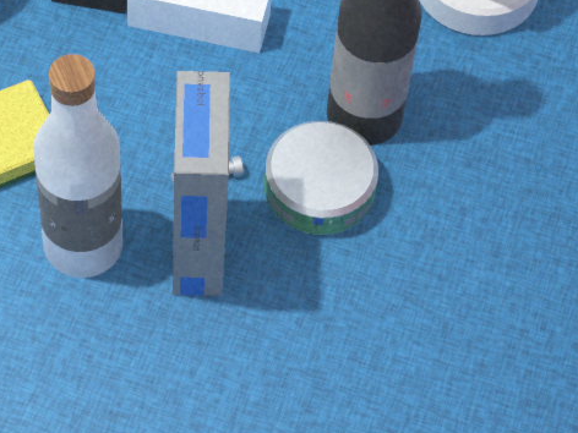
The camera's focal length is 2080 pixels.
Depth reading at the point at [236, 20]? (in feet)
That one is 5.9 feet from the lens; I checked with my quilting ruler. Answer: 5.9 feet
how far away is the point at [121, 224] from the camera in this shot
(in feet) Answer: 5.6 feet
